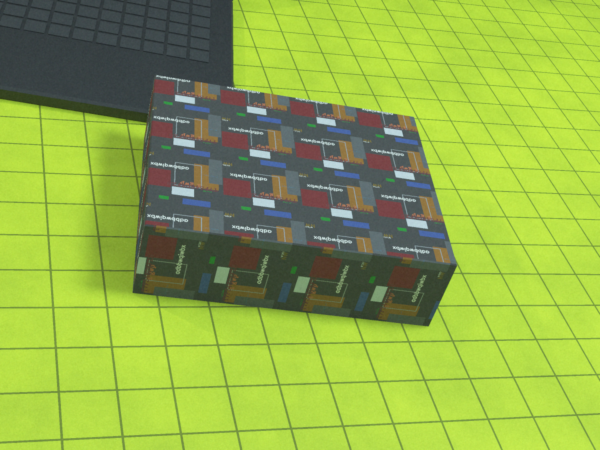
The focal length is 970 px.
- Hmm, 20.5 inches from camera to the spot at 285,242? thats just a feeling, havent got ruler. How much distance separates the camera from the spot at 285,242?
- about 22.9 inches
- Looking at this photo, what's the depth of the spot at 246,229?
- about 22.9 inches
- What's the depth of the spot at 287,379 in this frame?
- about 22.7 inches
